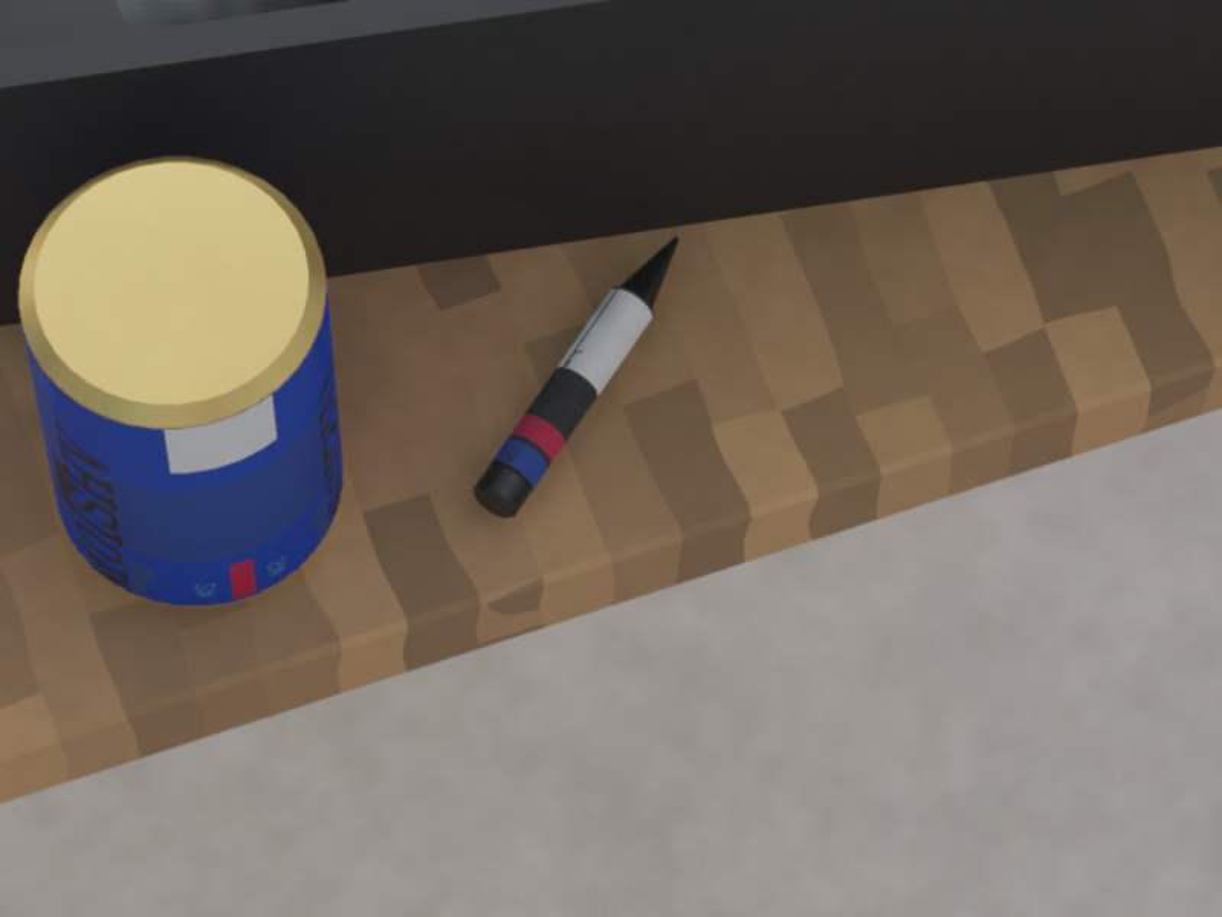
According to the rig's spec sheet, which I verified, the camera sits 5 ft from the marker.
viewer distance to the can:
5 ft
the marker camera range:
5 ft
